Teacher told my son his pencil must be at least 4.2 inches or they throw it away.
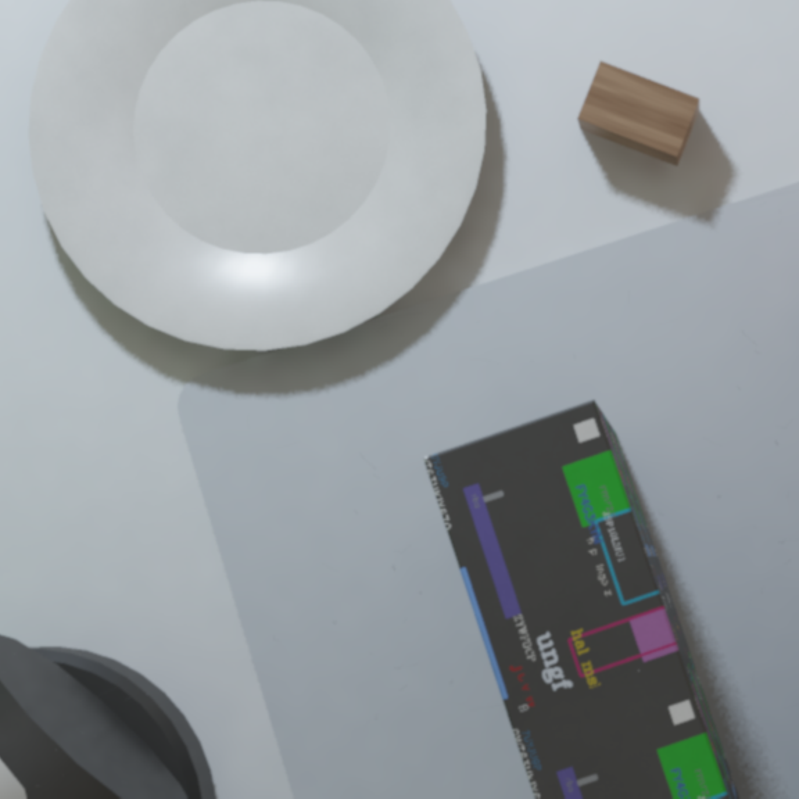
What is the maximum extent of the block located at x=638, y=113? About 1.8 inches.
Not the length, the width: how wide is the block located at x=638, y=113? About 1.1 inches.
